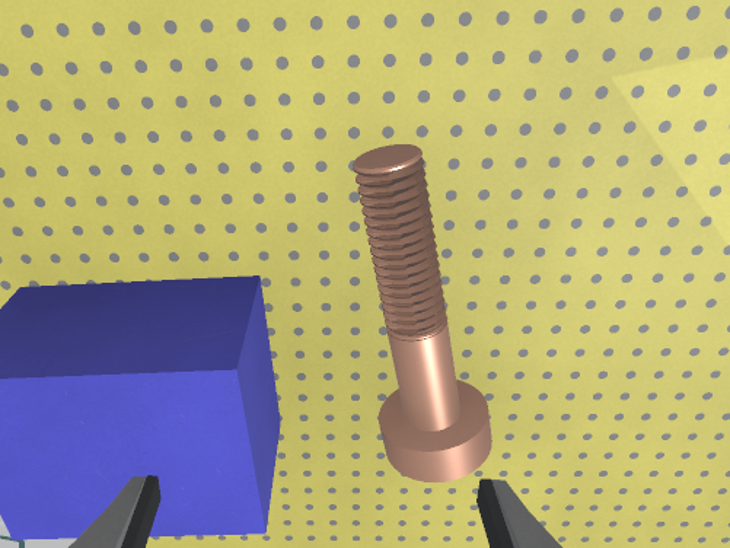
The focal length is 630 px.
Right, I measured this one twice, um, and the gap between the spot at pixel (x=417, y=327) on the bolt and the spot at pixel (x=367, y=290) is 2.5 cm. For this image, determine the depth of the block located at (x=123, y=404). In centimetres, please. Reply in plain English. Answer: The camera is 13.7 cm from the block located at (x=123, y=404).
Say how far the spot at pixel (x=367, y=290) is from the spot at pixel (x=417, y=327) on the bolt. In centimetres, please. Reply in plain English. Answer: I get 2.5 cm.
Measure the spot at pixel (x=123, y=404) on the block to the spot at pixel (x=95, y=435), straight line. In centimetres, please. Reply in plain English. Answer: 1.2 cm
